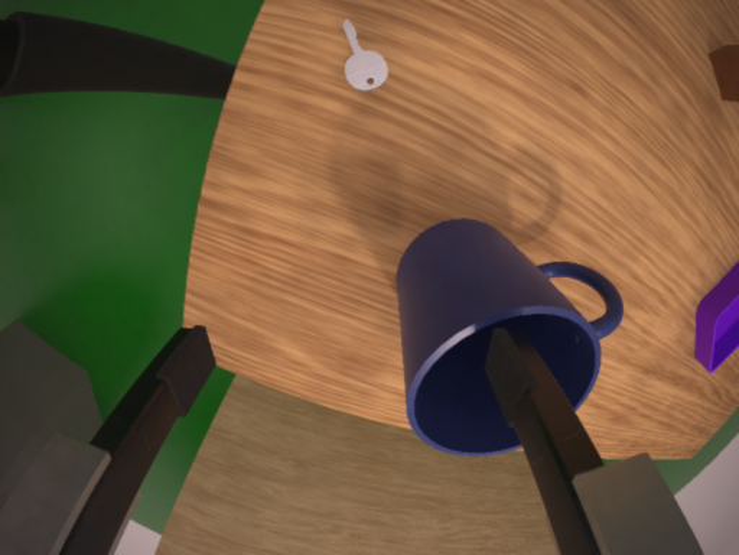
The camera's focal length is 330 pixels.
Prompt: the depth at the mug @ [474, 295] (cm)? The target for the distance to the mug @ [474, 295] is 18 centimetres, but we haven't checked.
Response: 12 centimetres

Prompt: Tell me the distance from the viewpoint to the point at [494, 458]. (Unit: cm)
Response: 72 centimetres

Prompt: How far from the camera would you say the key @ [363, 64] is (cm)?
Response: 16 centimetres

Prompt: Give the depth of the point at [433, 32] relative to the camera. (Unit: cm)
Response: 15 centimetres

